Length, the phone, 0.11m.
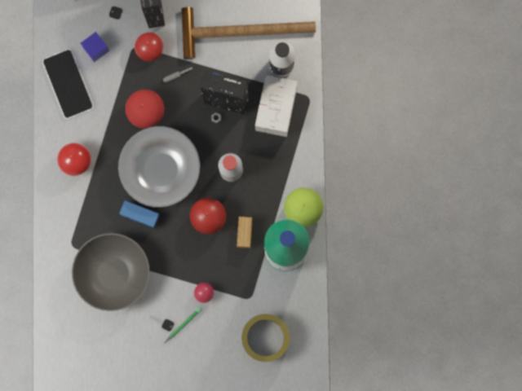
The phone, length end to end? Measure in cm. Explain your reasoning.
Real span = 11.0 cm (as stated)
So the length is 11.0 cm.
